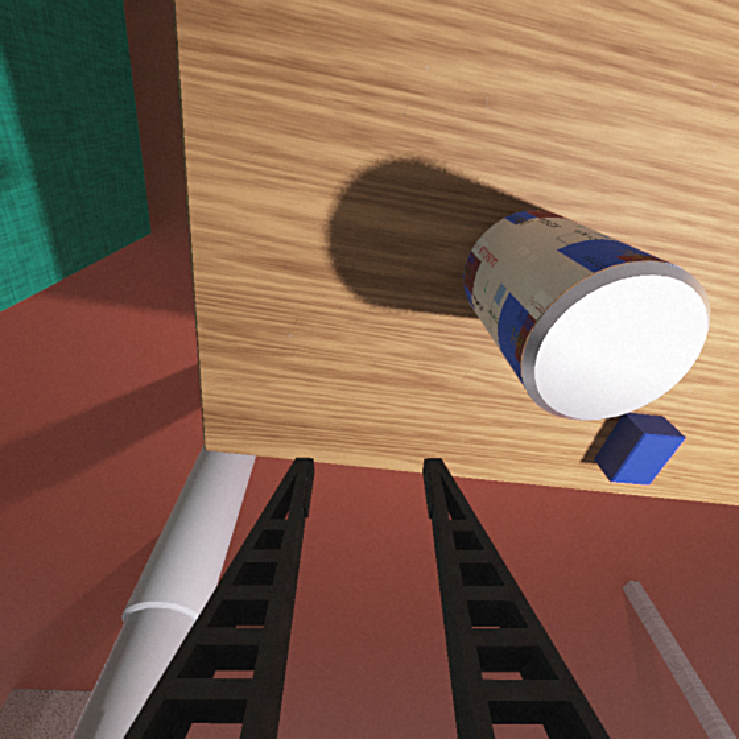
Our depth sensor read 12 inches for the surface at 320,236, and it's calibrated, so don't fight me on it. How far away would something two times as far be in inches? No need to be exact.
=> 24
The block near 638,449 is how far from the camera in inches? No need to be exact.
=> 15
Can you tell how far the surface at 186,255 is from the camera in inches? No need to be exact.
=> 43
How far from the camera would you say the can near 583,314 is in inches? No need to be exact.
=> 7
